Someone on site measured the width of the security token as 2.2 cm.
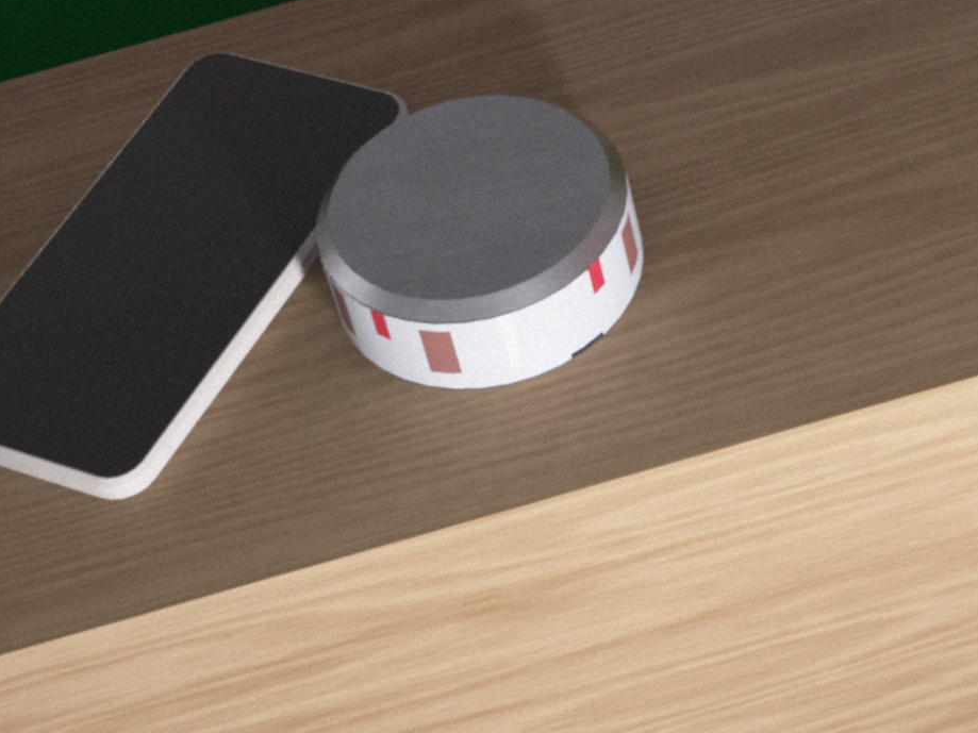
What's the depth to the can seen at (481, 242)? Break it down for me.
Actual size ≈ 8.3 cm
Endpoints: (330, 285), (631, 199)
Apparent size = sqrt((631 - 330)^2 + (285 - 199)^2) = 313 px
Focal length ≈ 3480 px
Depth = focal length * actual size / apparent size = 3480 * 8.3 / 313 = 92.3 cm
